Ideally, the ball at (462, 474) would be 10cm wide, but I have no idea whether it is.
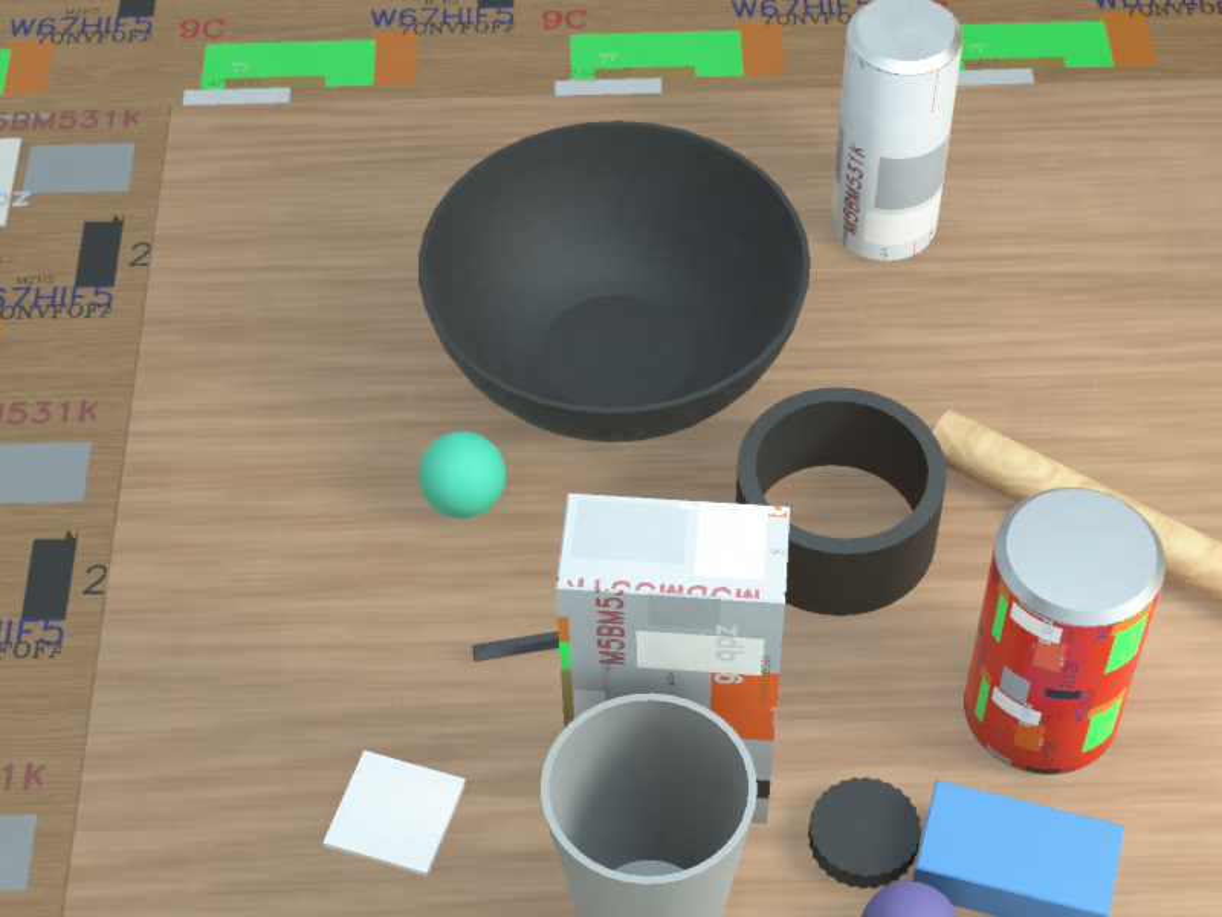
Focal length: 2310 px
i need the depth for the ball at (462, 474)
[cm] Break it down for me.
Real size ≈ 3.8 cm
Edges: (419, 474), (504, 474)
Apparent size = 504 - 419 = 85 px
Distance from the camera = focal length × real size / apparent size = 2310 × 3.8 / 85 = 103.3 cm
